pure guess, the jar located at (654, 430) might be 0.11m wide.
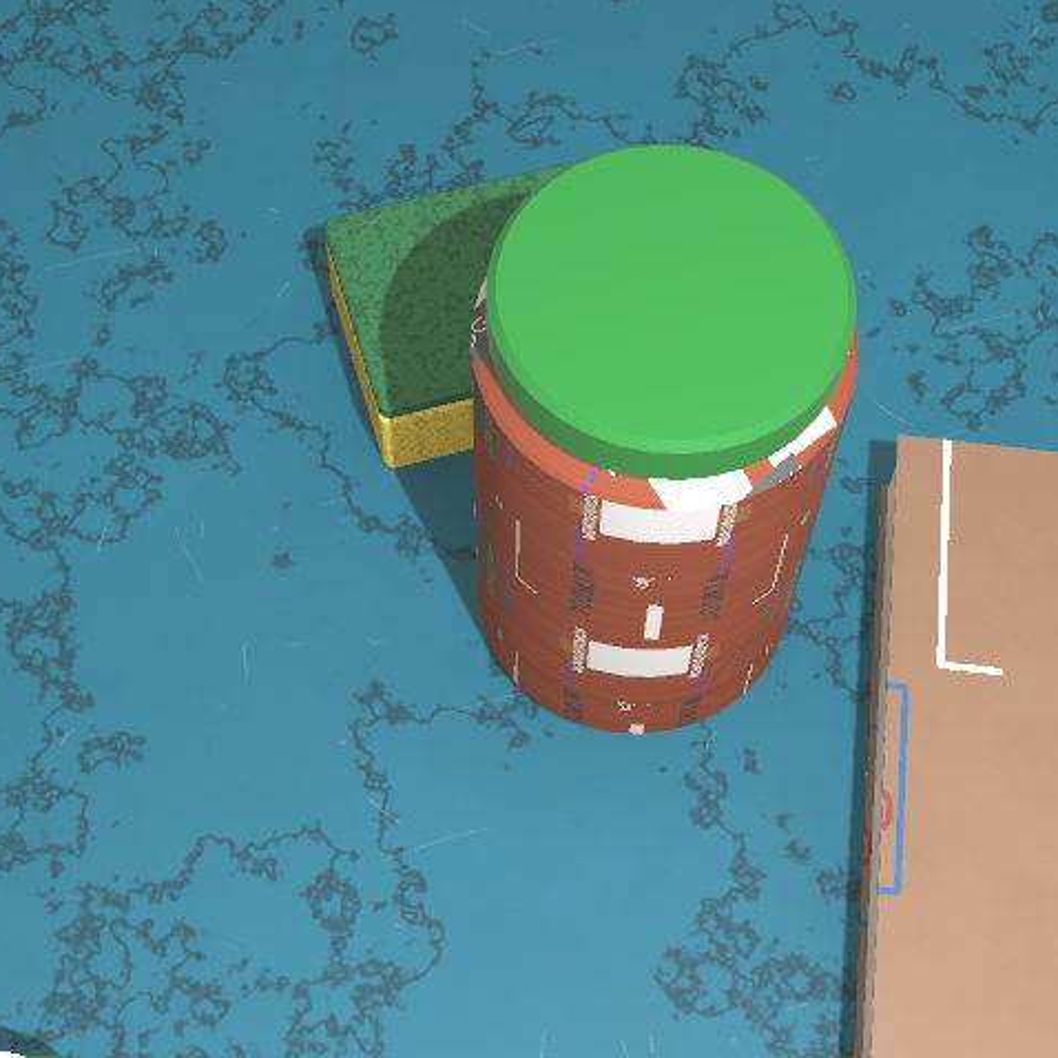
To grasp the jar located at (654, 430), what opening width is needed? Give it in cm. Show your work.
Distance ≈ 44.0 cm
Edge pixels: (474, 438), (839, 438)
Apparent size = 839 − 474 = 365 px
Focal length ≈ 2030 px
Physical size = distance × apparent size ÷ focal length = 44.0 × 365 ÷ 2030 = 7.9 cm
